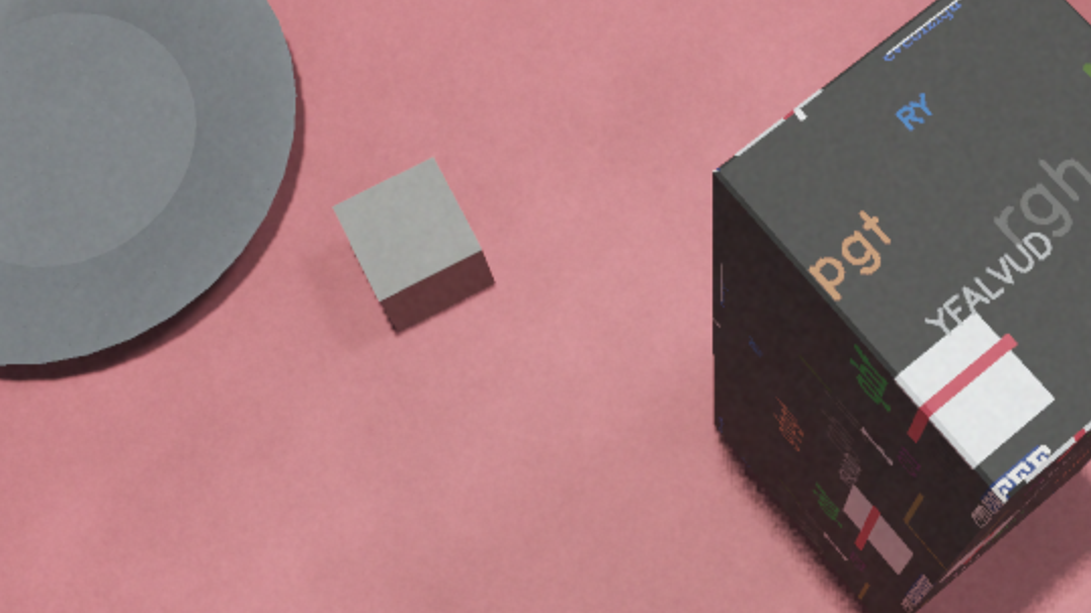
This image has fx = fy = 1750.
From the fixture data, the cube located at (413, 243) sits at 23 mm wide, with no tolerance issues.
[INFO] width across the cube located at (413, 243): 23 mm.
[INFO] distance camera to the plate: 398 mm.
